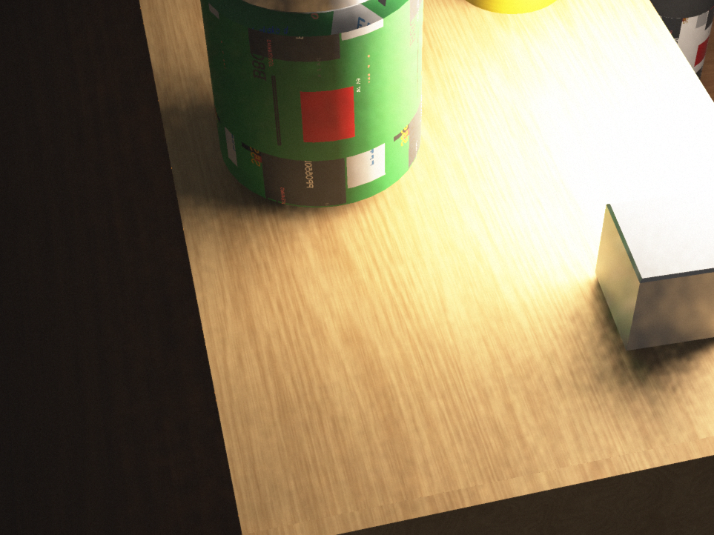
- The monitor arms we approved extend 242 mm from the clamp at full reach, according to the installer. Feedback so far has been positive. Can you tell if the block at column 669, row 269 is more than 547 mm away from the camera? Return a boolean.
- false
